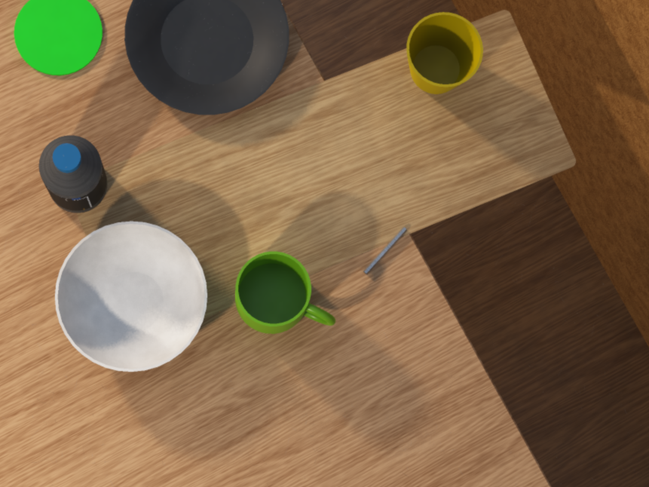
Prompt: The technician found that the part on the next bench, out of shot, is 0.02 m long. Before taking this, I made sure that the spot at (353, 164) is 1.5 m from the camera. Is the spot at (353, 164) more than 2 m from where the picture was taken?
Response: nope

